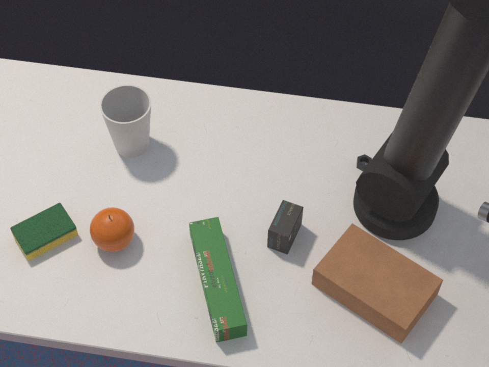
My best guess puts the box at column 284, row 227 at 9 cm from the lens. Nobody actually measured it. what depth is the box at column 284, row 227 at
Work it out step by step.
True size ≈ 8.2 cm
Opposite edges: (274, 249), (295, 204)
Apparent size = √((295 − 274)² + (249 − 204)²) = 50 px
Focal length ≈ 880 px
Depth = focal length × true size / apparent size = 880 × 8.2 / 50 = 144.3 cm
